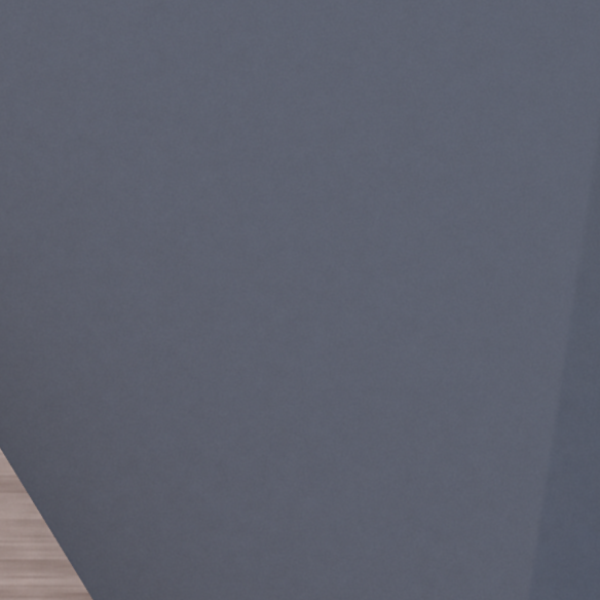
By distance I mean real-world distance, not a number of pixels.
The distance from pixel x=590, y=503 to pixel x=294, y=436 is 57 mm.
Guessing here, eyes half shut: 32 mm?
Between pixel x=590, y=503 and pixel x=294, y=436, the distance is 57 mm.
